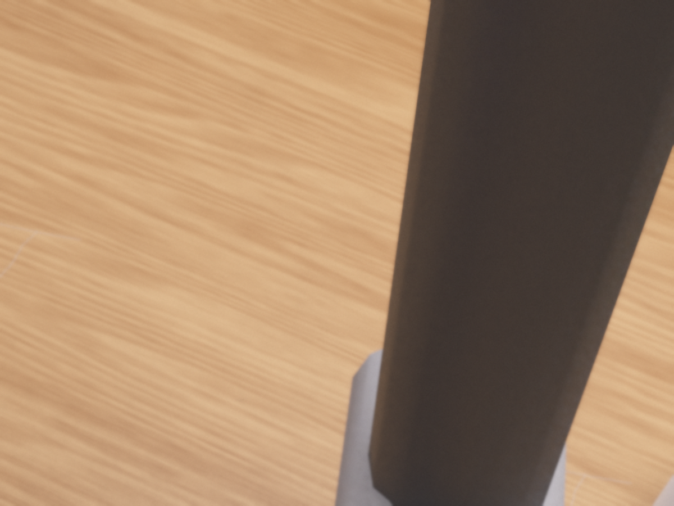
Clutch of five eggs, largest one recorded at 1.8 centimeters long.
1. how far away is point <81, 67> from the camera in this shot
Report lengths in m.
0.812 m.
